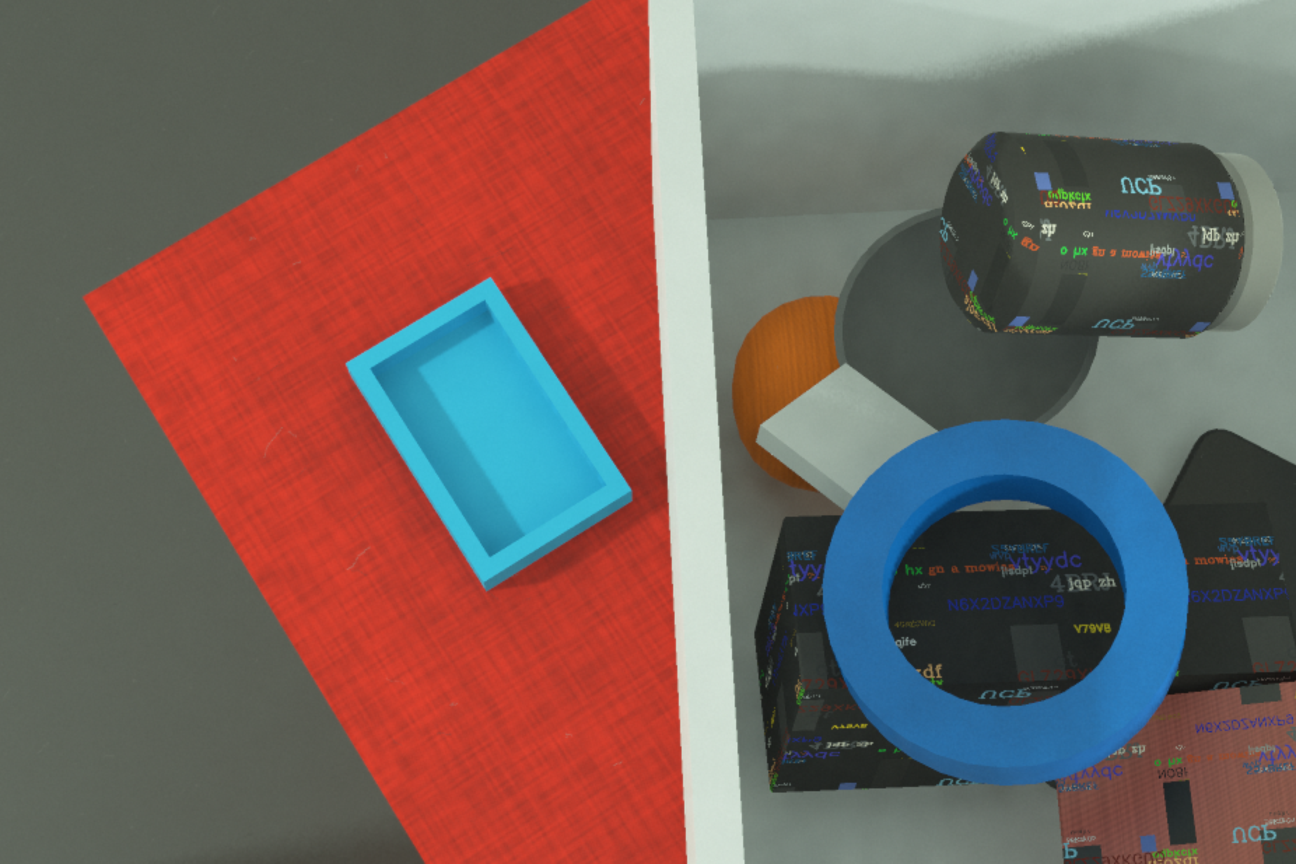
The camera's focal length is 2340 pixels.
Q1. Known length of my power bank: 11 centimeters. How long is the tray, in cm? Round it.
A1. 11 centimeters.

